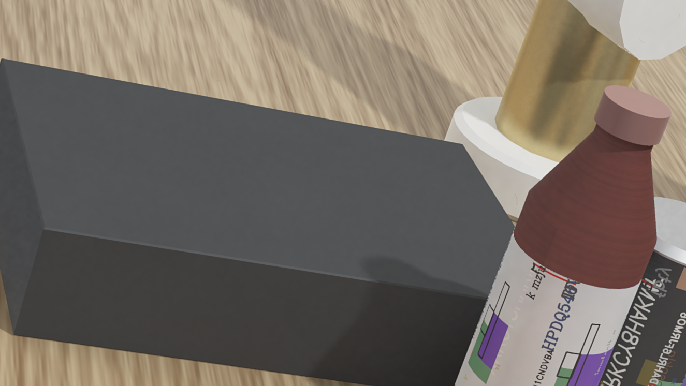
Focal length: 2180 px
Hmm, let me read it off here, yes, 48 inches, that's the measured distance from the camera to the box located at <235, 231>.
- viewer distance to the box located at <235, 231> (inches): 48
